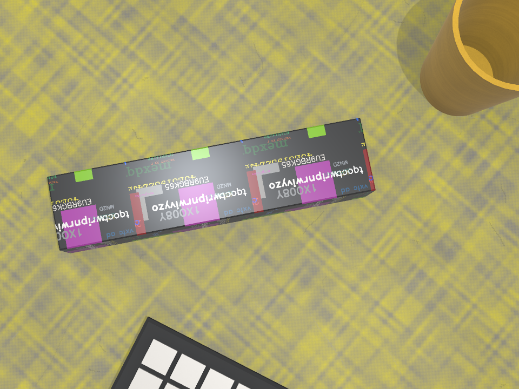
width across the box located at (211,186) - 46 mm
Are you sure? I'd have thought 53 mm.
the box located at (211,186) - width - 46 mm
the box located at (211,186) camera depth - 498 mm
